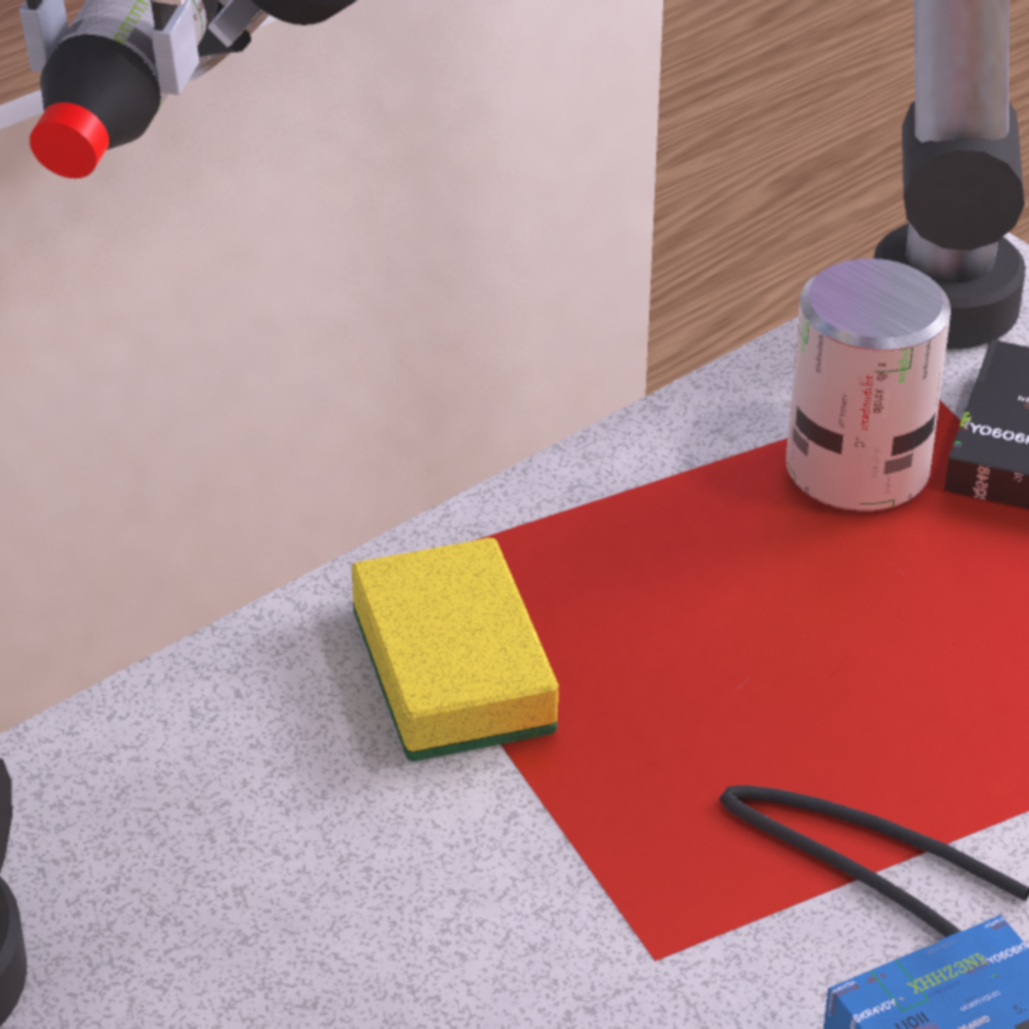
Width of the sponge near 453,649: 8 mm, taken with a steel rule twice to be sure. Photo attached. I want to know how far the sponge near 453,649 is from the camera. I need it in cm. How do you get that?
8 mm can't be right, so I'll go by the picture.
Physical span: about 7.6 cm
Edge pixels: (378, 675), (529, 620)
Apparent span = sqrt((529 - 378)^2 + (675 - 620)^2) = 161 px
Focal length: about 2870 px
Depth = focal length * physical span / apparent span = 2870 * 7.6 / 161 = 135.5 cm
